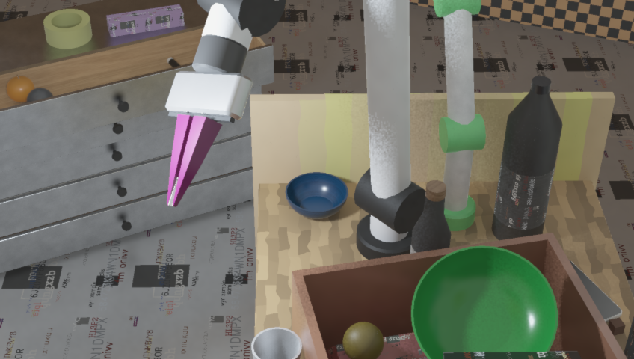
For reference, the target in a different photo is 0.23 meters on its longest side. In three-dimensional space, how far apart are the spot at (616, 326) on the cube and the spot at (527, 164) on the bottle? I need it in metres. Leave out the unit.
0.29

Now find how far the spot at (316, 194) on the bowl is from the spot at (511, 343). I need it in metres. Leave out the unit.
0.56

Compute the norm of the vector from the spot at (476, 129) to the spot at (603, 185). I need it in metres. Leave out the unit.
1.61

